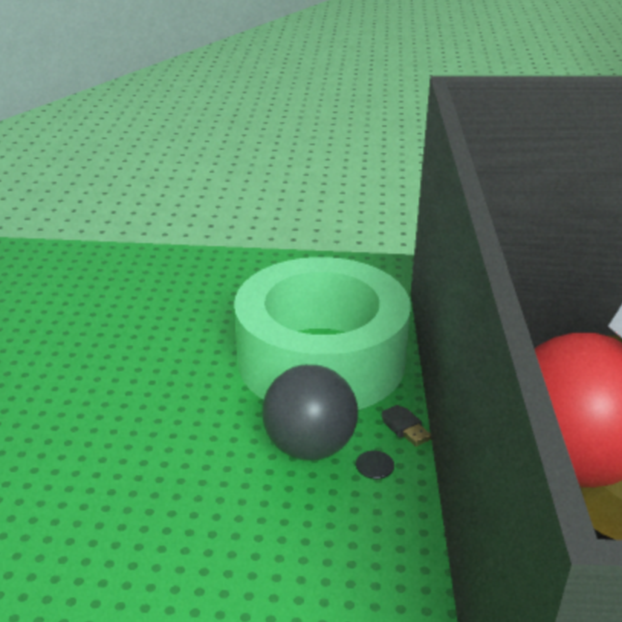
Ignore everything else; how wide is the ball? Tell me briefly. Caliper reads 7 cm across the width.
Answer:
The ball measures 7 cm across.
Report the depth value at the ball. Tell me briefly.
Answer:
The range from the camera to the ball is 61.6 cm.
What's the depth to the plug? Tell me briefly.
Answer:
The plug has a depth from the camera of 67.8 cm.
